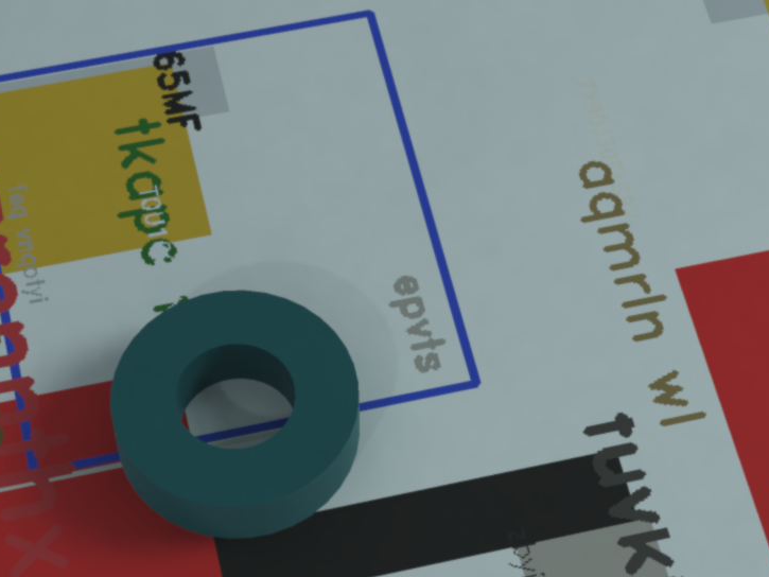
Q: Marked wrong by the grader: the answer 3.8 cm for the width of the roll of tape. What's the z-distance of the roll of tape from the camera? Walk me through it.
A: Actual size ≈ 6.5 cm
Edges: (111, 414), (359, 414)
Apparent size = 359 − 111 = 248 px
Focal length ≈ 2480 px
Depth = focal length × actual size / apparent size = 2480 × 6.5 / 248 = 65.0 cm
